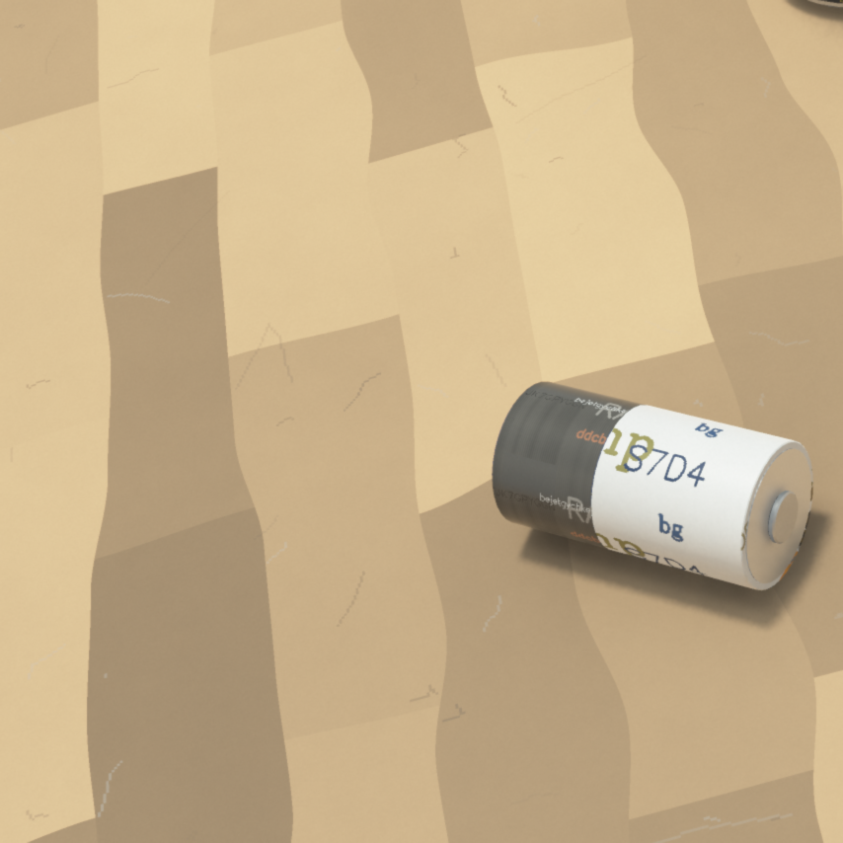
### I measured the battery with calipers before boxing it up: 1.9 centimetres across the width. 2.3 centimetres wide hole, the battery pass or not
yep

